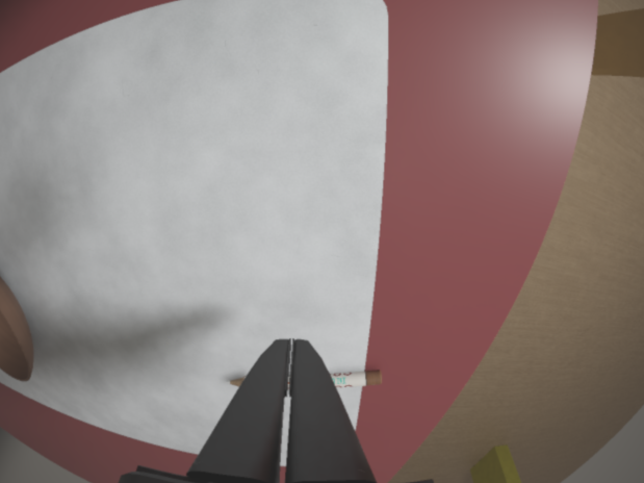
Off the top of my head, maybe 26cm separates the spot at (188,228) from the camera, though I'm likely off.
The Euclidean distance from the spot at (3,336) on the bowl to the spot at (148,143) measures 31.9cm.
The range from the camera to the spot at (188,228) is 16.7cm.
